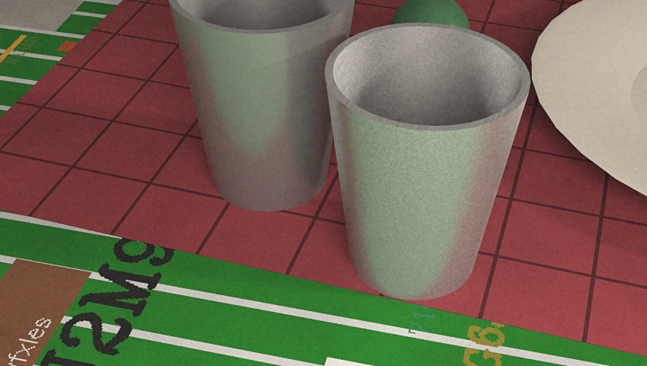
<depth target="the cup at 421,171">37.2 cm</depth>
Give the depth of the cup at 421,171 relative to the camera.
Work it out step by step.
Depth = 37.2 cm (as stated)
So the depth is 37.2 cm.
